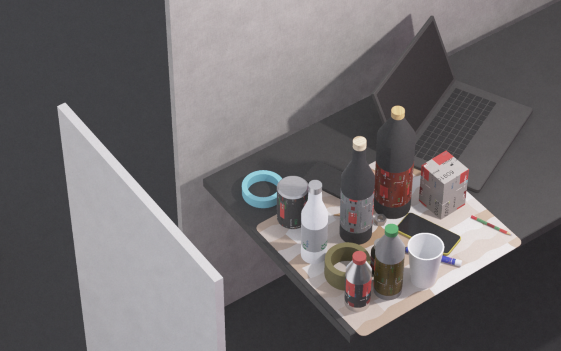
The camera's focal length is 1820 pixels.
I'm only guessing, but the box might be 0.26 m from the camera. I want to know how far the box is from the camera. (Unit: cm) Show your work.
Physical size ≈ 15.9 cm
Edges: (440, 218), (446, 150)
Apparent size = sqrt((446 - 440)^2 + (218 - 150)^2) = 68 px
Depth = focal length * physical size / apparent size = 1820 * 15.9 / 68 = 425.6 cm
